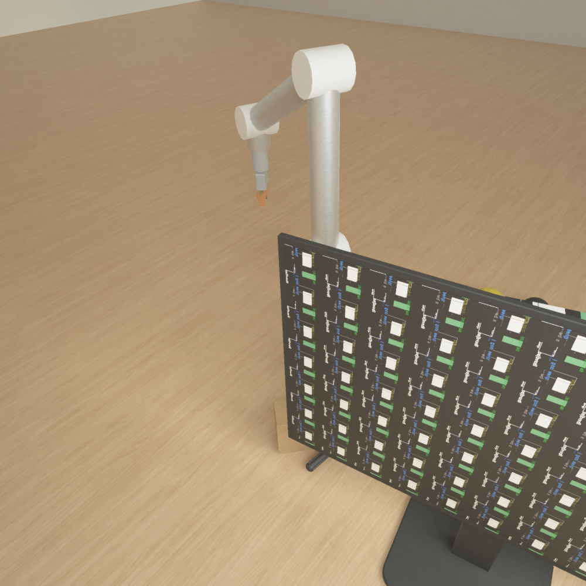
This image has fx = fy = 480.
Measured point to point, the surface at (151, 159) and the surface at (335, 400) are 157.1 centimeters apart.
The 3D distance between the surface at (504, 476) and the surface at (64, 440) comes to 77.1 centimeters.
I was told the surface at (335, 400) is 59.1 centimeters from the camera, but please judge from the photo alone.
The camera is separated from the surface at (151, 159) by 192.2 centimeters.
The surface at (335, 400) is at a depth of 64.6 centimeters.
